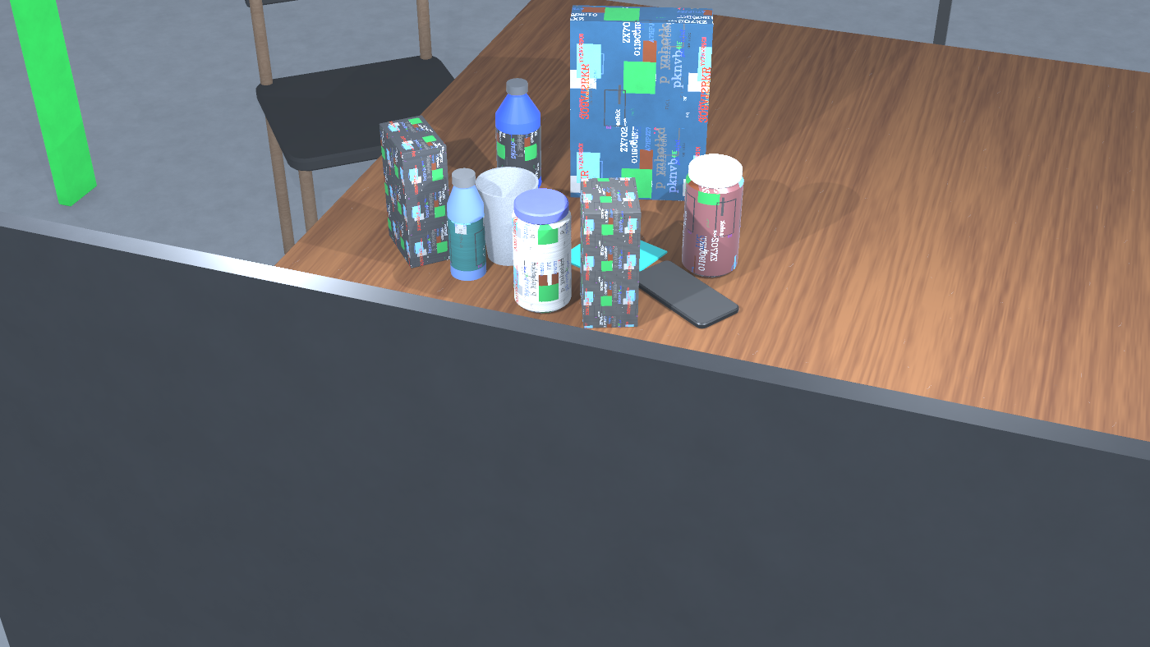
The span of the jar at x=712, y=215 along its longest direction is 16 cm.
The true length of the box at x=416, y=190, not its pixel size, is 20 cm.
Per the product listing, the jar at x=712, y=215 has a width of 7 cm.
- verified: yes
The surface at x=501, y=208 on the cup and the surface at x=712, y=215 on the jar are 27 cm apart.
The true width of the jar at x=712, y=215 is 7 cm.
